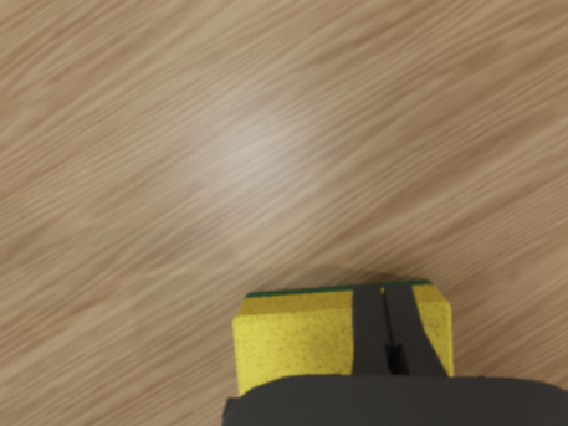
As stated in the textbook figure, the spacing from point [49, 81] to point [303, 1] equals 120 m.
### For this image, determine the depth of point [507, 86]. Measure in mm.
About 154 millimeters.

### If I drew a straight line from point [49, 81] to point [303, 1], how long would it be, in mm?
I think there's been a mix-up: it looks like 120 millimeters, not 120 m.

